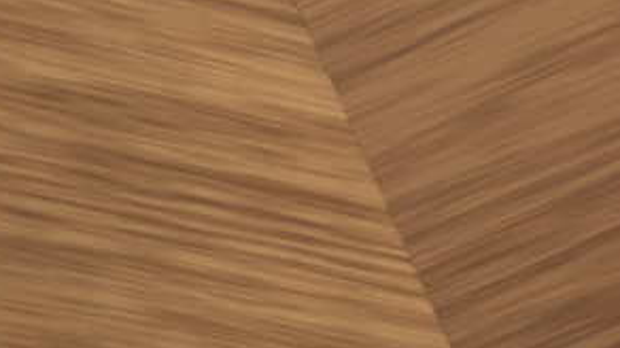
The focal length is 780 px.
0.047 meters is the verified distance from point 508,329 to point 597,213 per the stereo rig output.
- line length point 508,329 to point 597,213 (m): 0.047
